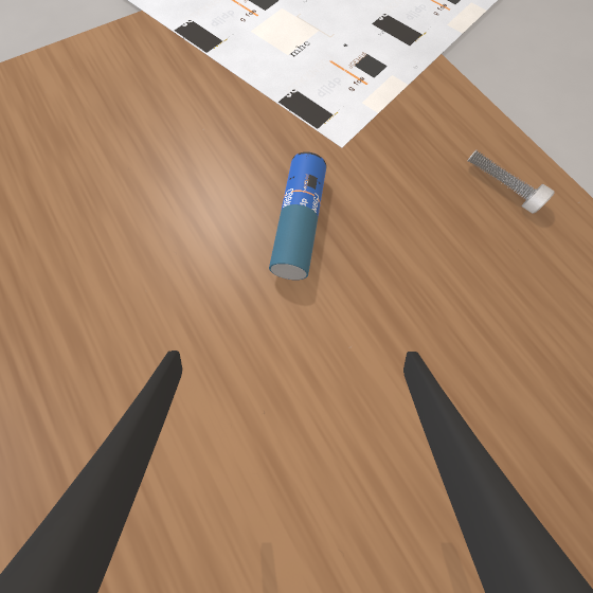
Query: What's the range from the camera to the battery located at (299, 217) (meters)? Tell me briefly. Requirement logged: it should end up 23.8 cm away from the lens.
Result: I'd say 0.18 metres.
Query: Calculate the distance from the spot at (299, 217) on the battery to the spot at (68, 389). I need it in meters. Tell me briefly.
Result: Roughly 0.143 metres.
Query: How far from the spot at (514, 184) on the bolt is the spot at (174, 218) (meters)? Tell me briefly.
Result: Just about 0.2 metres.
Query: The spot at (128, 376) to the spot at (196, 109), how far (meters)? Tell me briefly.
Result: It comes to 0.175 metres.
